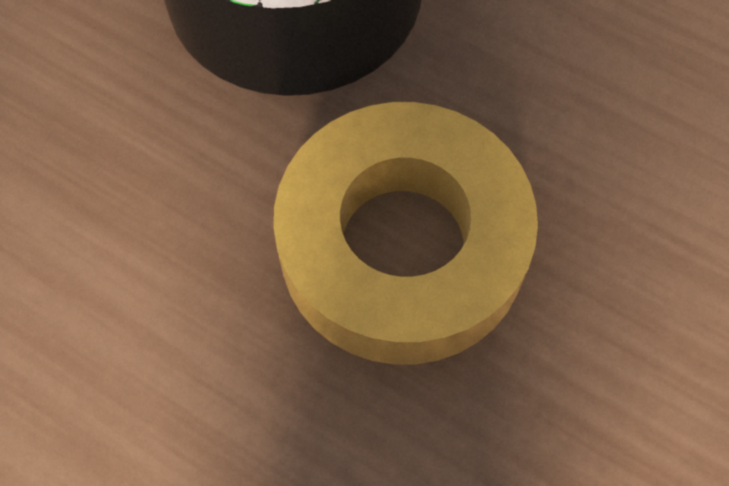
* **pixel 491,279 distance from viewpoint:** 22 centimeters
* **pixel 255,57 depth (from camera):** 25 centimeters
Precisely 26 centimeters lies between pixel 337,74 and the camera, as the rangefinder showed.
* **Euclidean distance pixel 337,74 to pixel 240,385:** 9 centimeters
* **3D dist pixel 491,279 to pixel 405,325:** 2 centimeters
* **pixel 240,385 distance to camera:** 23 centimeters
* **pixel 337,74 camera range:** 26 centimeters
